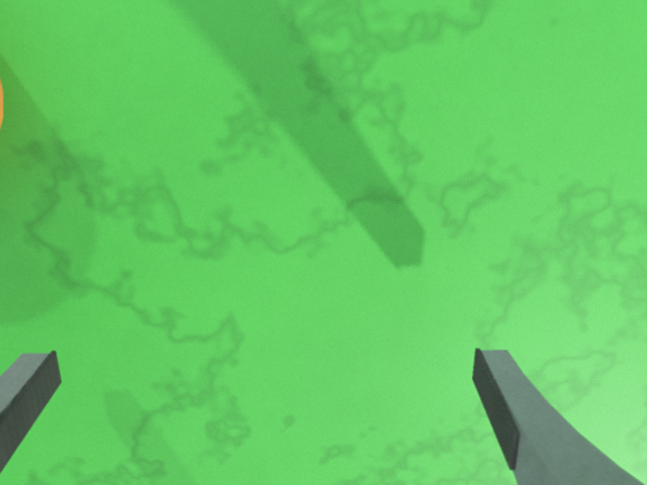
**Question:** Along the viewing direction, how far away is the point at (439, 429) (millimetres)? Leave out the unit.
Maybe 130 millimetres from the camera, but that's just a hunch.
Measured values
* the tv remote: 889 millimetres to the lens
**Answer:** 143

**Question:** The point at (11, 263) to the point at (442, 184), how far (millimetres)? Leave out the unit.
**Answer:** 88

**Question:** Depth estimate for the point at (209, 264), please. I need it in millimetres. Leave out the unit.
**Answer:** 125

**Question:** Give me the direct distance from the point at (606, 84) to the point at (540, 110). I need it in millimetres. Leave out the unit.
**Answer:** 13

